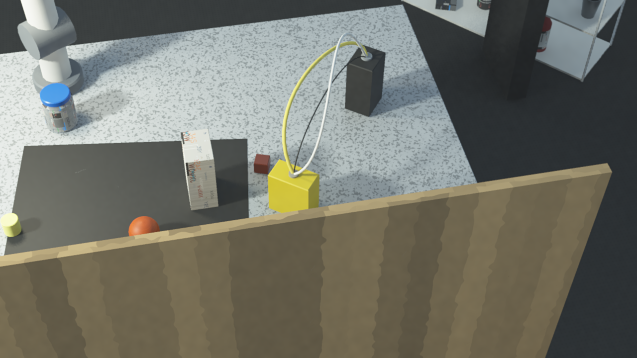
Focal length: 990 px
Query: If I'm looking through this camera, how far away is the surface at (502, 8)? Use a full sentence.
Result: Along the camera's viewing axis, the surface at (502, 8) is 11.8 ft out.
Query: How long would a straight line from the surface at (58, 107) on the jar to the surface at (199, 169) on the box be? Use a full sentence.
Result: Measured point to point, the surface at (58, 107) on the jar and the surface at (199, 169) on the box are 1.4 ft apart.
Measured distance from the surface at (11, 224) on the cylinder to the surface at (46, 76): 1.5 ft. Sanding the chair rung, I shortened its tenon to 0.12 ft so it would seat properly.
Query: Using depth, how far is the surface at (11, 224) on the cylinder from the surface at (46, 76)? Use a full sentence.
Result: Between the surface at (11, 224) on the cylinder and the surface at (46, 76), the distance is 1.5 ft.
